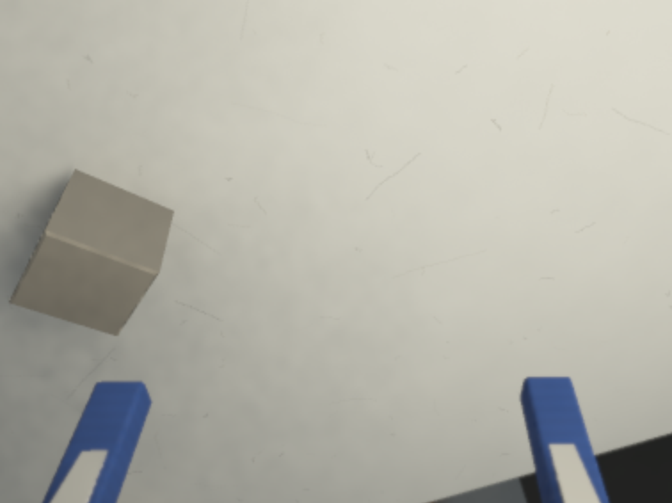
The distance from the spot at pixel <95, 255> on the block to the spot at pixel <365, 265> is 0.106 m.
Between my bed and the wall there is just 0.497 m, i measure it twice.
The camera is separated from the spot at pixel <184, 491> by 0.364 m.
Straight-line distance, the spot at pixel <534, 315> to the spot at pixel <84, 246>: 0.198 m.
